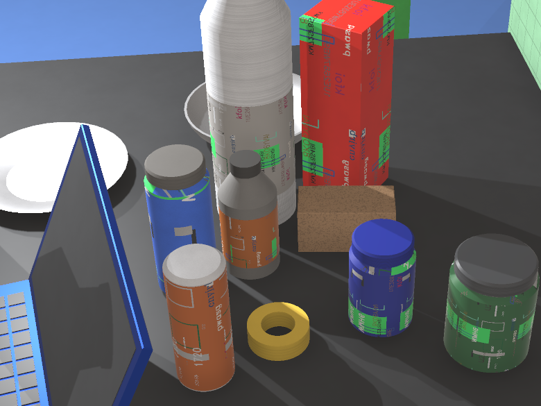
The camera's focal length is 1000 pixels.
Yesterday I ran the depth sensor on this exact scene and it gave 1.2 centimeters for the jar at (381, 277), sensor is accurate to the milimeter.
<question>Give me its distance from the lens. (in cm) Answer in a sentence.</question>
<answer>1.2 centimeters can't be right. It looks like about 88.4 centimeters.</answer>
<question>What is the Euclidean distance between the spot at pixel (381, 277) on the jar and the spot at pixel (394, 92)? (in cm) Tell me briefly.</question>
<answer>Straight line: 45.6 centimeters.</answer>
